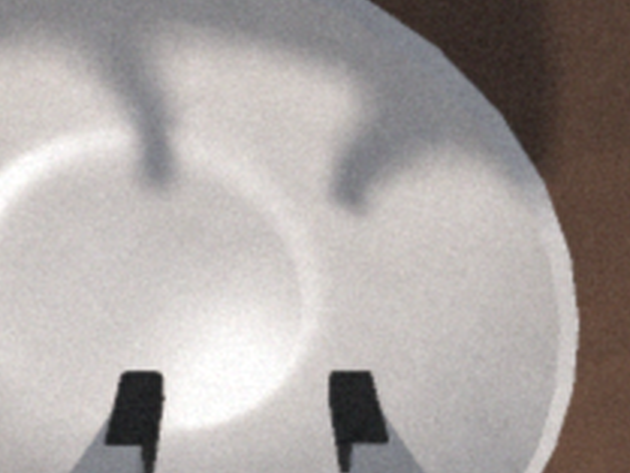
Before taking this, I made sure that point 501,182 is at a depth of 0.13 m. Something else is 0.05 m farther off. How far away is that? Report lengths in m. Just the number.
0.18
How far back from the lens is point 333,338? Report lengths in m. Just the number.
0.18
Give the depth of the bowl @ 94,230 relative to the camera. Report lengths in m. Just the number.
0.16
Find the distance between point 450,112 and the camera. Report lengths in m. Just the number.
0.12
